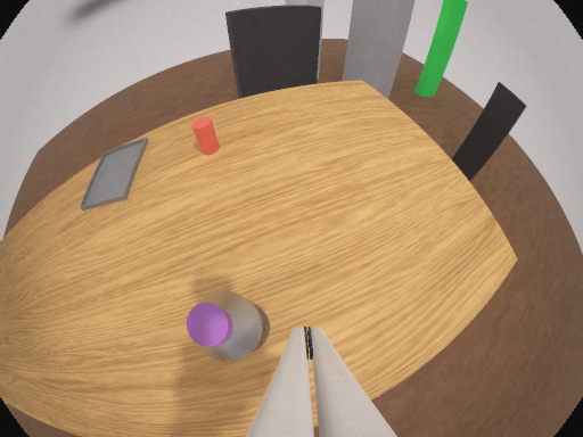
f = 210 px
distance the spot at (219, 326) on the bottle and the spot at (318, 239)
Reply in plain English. The straight-line distance between the spot at (219, 326) on the bottle and the spot at (318, 239) is 190 mm.
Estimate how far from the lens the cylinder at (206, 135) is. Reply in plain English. The camera depth at the cylinder at (206, 135) is 330 mm.
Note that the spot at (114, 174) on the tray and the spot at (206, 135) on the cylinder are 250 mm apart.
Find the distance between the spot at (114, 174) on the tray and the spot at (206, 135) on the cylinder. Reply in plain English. The Euclidean distance from the spot at (114, 174) on the tray to the spot at (206, 135) on the cylinder measures 250 mm.
